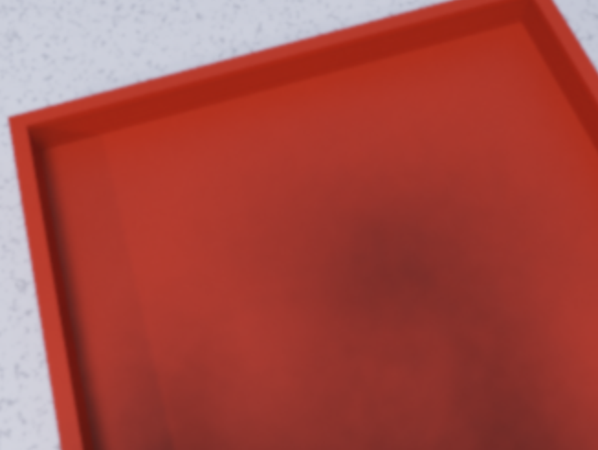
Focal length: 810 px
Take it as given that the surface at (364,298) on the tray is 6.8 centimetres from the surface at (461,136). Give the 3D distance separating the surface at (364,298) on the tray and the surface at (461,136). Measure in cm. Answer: 6.8 centimeters.
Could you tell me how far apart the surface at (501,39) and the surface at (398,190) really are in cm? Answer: 7.4 centimeters.
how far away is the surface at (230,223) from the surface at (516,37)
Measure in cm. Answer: 12.5 centimeters.
